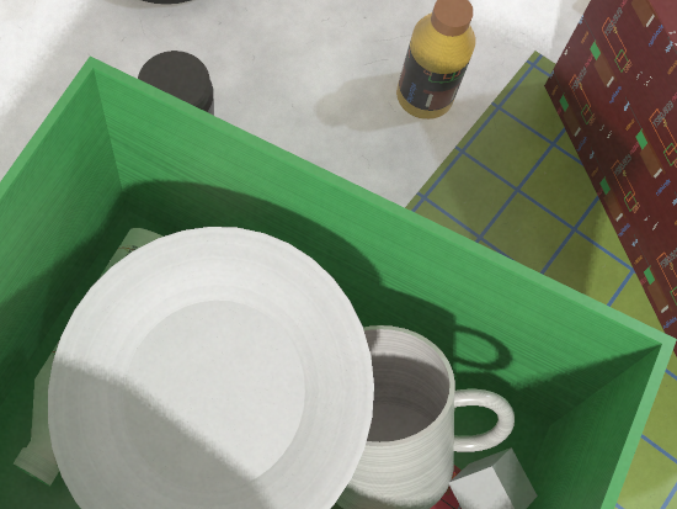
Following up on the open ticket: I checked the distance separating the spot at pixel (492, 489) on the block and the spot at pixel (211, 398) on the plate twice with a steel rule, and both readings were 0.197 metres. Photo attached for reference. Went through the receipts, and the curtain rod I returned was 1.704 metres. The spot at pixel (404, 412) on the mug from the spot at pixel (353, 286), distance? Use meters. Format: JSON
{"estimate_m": 0.099}
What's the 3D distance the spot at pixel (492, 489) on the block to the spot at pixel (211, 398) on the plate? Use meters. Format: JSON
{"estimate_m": 0.197}
